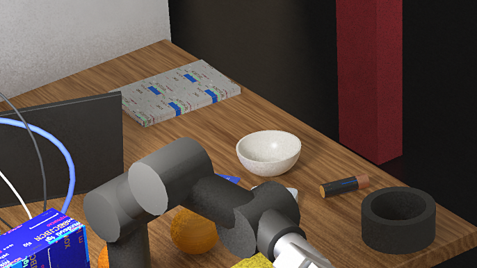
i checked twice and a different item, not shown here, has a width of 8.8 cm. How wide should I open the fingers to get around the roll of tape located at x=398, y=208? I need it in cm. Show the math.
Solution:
Distance from the camera ≈ 244.1 cm
Opposite edges: (361, 220), (435, 220)
Size in the image = 435 − 361 = 74 px
Focal length ≈ 1770 px
Physical size = distance from the camera × size in the image ÷ focal length = 244.1 × 74 ÷ 1770 = 10.2 cm
